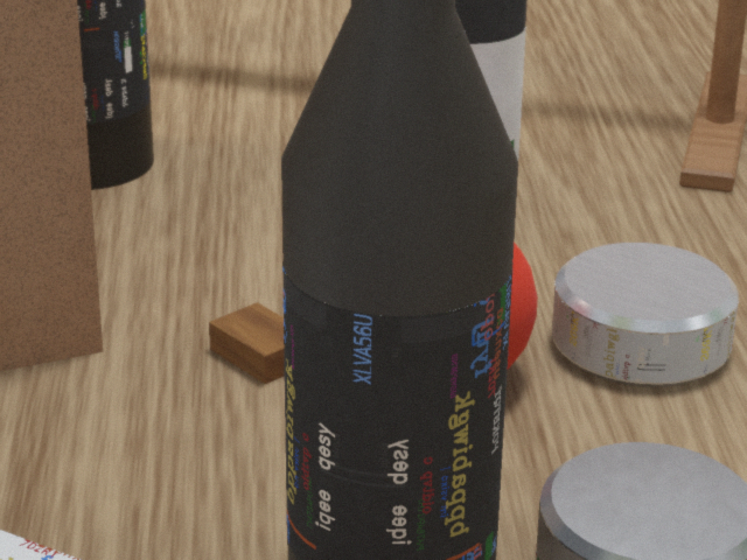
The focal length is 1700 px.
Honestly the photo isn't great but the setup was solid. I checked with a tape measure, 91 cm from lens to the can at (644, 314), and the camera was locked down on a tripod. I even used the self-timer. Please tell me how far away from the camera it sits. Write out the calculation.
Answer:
Depth: about 91.0 cm (from the question)
So the depth is 91.0 cm.
